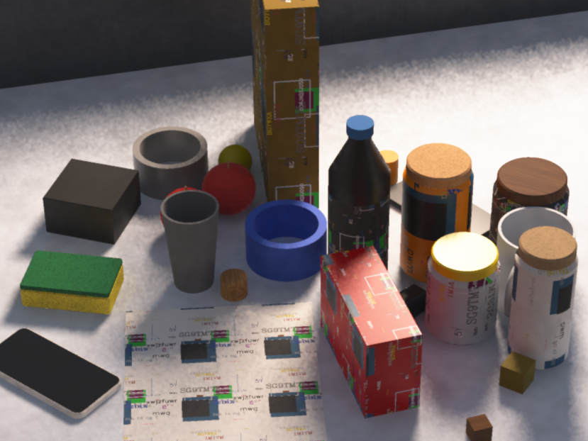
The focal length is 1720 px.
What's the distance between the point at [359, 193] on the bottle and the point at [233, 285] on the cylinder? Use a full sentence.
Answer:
From the point at [359, 193] on the bottle to the point at [233, 285] on the cylinder it is 0.19 m.
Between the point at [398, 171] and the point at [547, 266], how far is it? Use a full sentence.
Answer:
The distance from the point at [547, 266] to the point at [398, 171] is 0.41 m.
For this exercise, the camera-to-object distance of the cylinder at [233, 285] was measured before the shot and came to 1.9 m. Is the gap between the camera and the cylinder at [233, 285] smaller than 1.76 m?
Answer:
no
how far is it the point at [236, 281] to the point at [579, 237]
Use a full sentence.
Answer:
Taking depth into account, the point at [236, 281] and the point at [579, 237] are 0.41 m apart.
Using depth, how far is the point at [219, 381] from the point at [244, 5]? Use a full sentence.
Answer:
The straight-line distance between the point at [219, 381] and the point at [244, 5] is 0.66 m.
